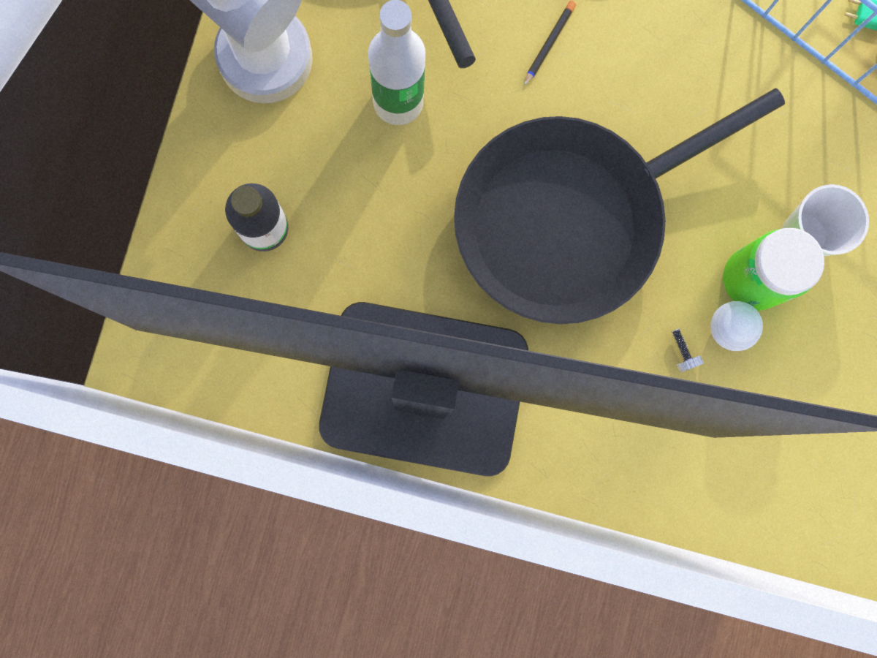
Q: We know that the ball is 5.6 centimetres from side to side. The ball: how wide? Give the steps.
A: True size = 5.6 cm (from the question)
No estimate is needed, so the answer is 5.6 cm.
